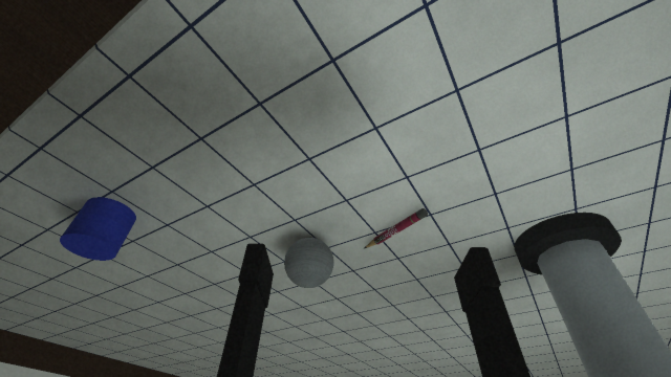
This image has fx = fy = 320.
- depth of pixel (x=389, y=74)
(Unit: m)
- 0.203 m
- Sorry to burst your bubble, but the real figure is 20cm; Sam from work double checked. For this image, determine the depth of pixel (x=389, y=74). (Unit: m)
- 0.2 m
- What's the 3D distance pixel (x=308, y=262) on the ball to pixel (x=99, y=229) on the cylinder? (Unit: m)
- 0.184 m
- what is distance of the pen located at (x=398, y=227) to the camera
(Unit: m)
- 0.307 m
